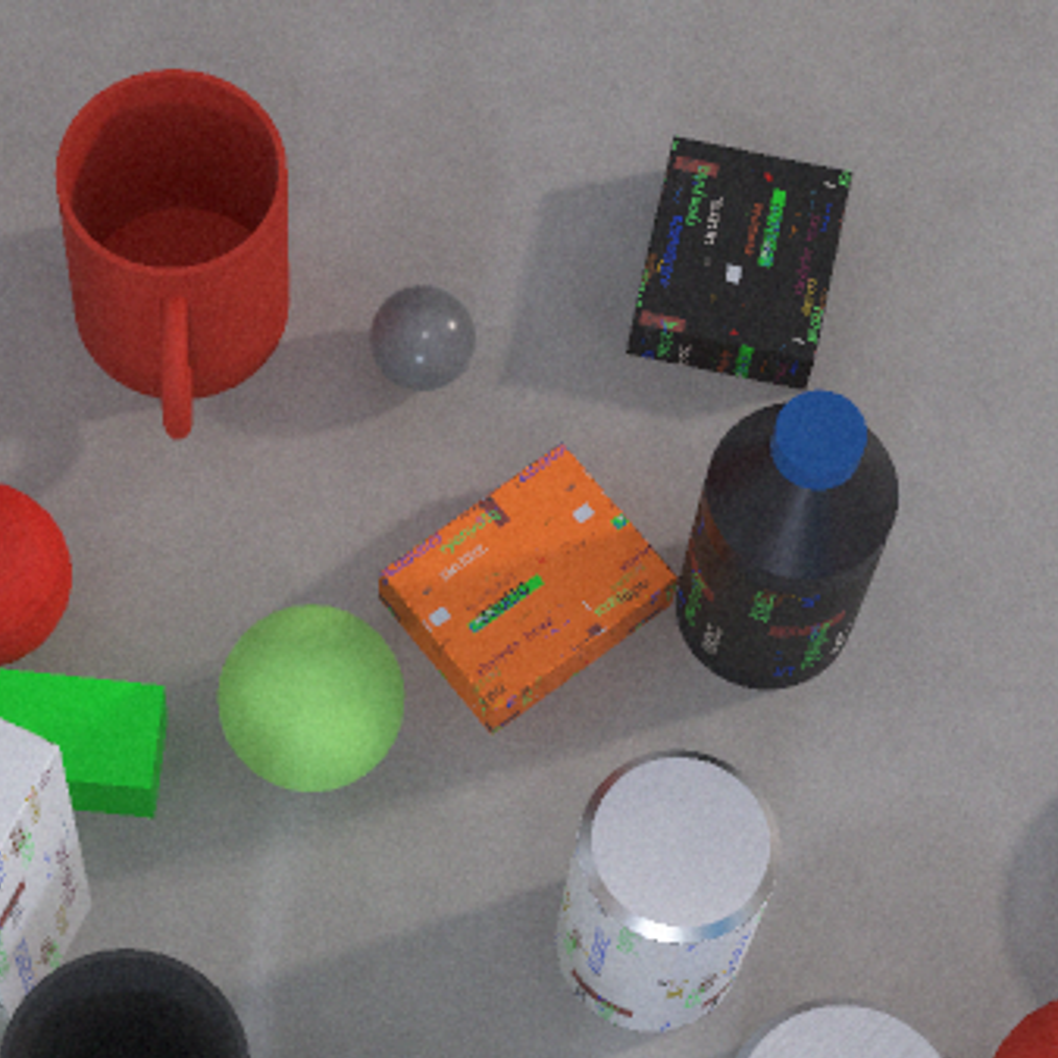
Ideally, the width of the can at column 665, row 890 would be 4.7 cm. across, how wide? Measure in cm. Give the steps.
Depth ≈ 115.1 cm
Endpoints: (574, 860), (755, 921)
Size in pixels = sqrt((755 - 574)^2 + (921 - 860)^2) = 191 px
Focal length ≈ 3560 px
Real size = depth * size in pixels / focal length = 115.1 * 191 / 3560 = 6.2 cm
